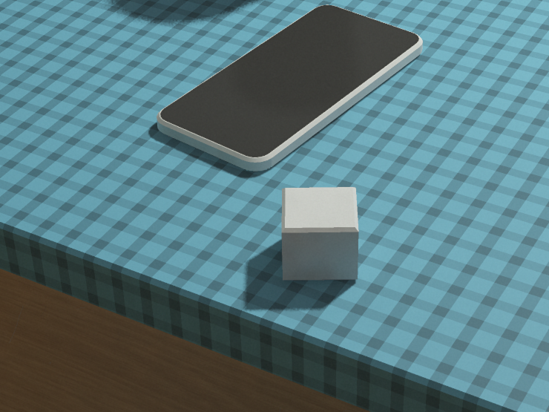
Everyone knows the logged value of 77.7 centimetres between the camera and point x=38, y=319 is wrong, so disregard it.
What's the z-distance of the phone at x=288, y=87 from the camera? Roughly 67 centimetres
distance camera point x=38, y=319 Roughly 155.7 centimetres
